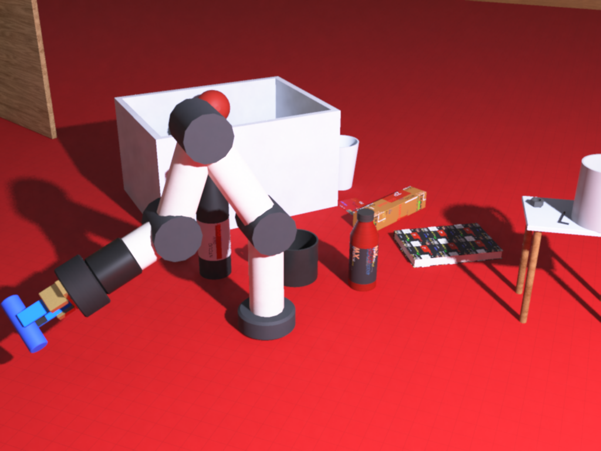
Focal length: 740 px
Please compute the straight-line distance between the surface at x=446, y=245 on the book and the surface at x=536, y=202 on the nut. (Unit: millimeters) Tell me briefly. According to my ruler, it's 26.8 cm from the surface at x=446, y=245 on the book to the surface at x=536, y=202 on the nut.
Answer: It comes to 268 mm.
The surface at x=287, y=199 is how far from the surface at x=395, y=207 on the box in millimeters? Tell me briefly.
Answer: Straight line: 230 mm.
